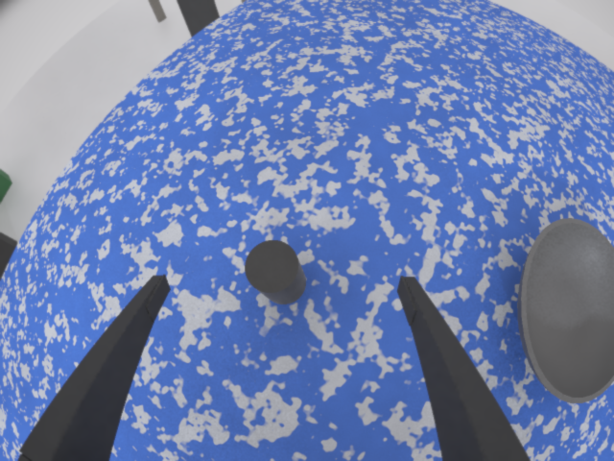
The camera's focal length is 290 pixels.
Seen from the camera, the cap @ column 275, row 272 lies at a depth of 11.4 cm.
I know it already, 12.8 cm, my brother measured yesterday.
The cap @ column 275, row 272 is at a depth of 12.8 cm.
